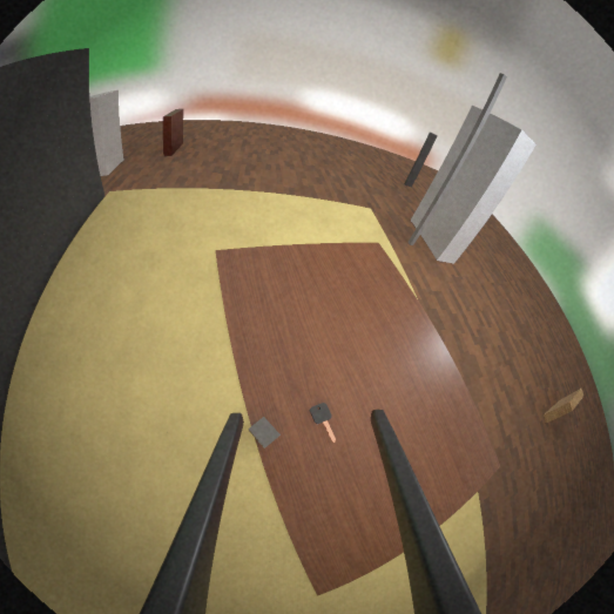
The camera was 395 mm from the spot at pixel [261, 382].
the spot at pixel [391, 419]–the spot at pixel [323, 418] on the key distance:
133 mm
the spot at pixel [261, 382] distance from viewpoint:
395 mm
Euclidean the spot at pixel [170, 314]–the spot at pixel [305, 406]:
301 mm
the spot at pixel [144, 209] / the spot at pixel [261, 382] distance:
601 mm
